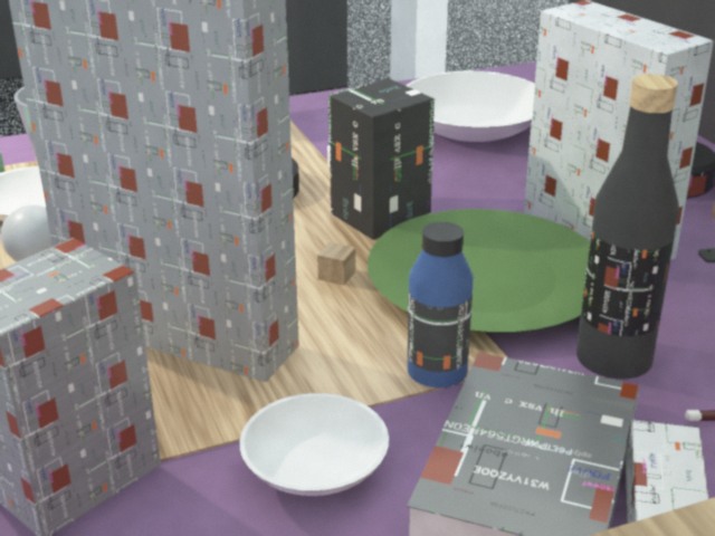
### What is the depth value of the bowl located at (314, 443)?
733 millimetres.

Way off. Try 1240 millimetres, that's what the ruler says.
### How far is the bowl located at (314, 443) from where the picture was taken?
1240 millimetres.

